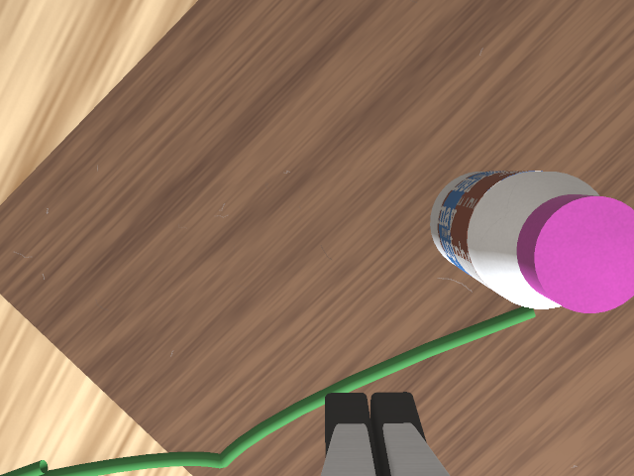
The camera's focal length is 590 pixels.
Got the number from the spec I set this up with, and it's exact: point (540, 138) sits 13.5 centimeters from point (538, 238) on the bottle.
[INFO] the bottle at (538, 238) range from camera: 17.7 centimeters
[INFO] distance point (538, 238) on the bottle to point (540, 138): 13.5 centimeters
